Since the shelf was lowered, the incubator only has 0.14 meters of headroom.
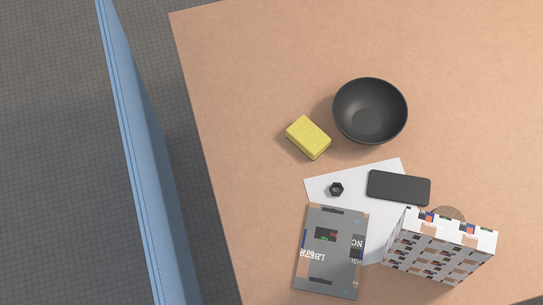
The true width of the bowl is 0.2 meters.
